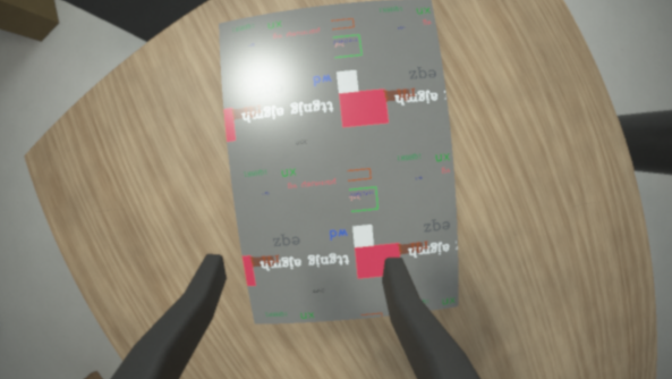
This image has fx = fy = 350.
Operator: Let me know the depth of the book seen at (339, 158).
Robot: 9.5in.
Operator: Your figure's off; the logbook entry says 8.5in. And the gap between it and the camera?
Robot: 8.5in.
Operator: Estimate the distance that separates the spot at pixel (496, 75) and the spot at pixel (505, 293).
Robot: 6.4in.
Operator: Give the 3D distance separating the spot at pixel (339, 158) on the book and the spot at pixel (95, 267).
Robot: 9.2in.
